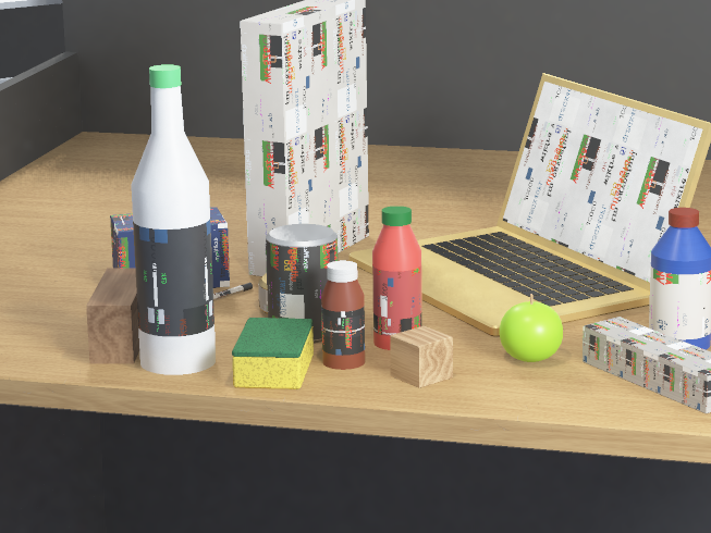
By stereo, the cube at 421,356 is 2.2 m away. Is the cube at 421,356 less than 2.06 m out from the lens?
no
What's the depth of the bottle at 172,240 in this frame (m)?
2.21 m
